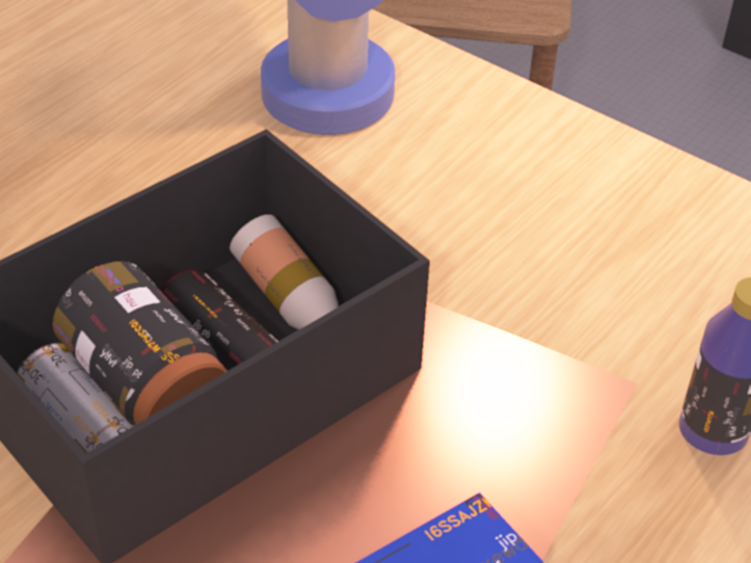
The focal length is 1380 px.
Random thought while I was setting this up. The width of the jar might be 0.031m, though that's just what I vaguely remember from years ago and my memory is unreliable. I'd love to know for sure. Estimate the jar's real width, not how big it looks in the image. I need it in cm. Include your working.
Distance from the camera ≈ 98.6 cm
Endpoints: (90, 376), (173, 306)
Size in pixels = √((173 − 90)² + (376 − 306)²) = 109 px
Physical size = distance from the camera × size in pixels / focal length = 98.6 × 109 / 1380 = 7.8 cm
